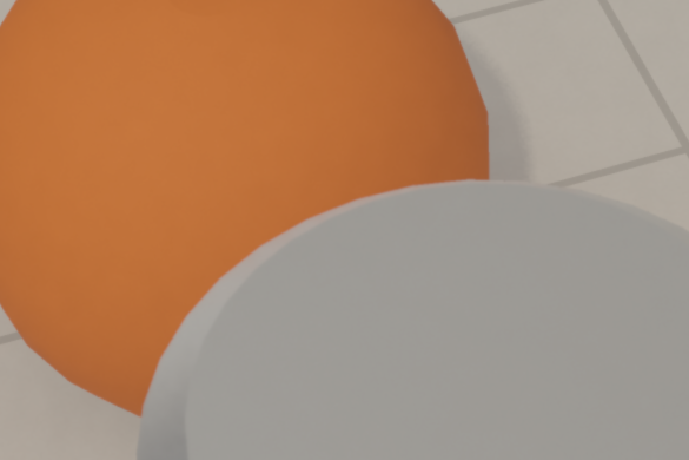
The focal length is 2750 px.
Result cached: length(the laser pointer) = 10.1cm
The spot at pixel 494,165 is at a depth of 40.4cm.
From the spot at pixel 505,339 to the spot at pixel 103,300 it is 13.2cm.
